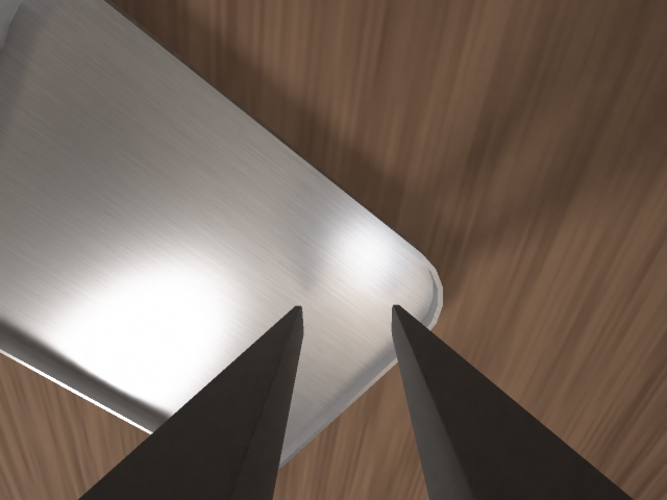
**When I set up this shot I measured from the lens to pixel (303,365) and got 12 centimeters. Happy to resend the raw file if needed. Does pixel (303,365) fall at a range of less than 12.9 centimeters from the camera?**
Yes

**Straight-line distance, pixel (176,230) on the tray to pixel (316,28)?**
7.8 centimeters

